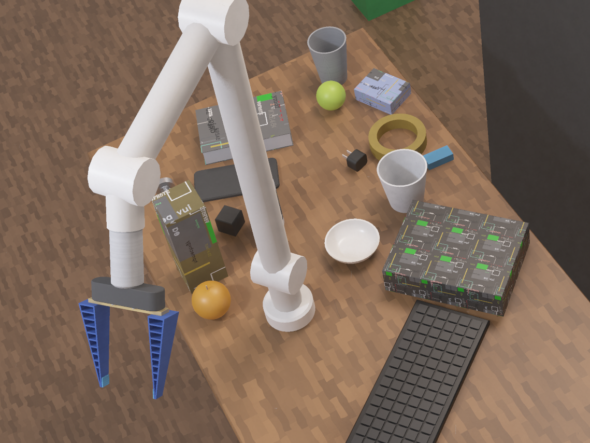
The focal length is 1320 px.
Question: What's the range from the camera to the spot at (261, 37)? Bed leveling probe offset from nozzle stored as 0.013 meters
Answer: around 3.86 meters

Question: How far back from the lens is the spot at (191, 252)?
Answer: around 2.24 meters

